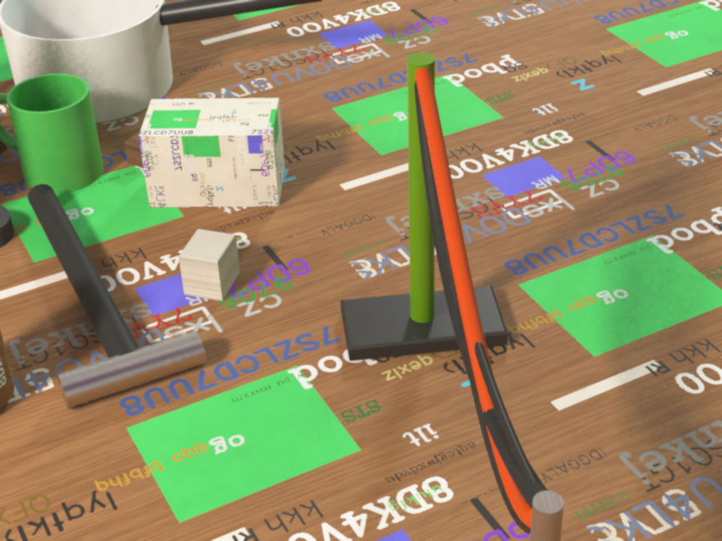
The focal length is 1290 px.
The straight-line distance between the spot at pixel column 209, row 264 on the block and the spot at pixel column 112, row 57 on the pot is 0.333 m.
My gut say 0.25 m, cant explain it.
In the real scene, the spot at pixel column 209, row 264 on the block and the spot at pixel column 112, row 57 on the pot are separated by 0.333 m, point to point.
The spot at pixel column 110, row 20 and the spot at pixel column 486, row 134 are 0.452 m apart.
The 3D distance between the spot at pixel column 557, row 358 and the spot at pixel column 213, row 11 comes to 0.54 m.
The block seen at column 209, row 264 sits 1.054 m from the camera.
